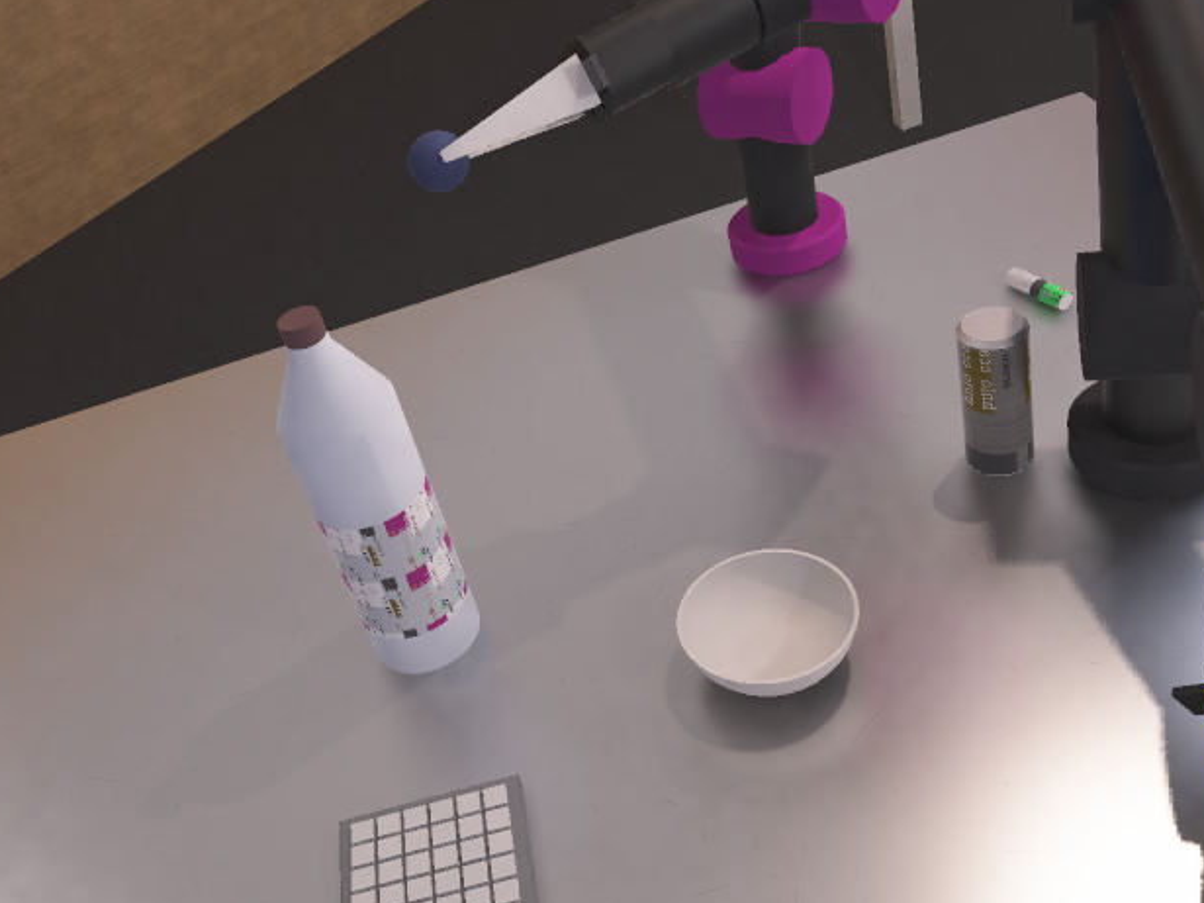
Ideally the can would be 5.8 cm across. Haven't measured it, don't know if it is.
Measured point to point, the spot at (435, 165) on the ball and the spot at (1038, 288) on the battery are 61.4 cm apart.
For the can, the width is 5 cm.
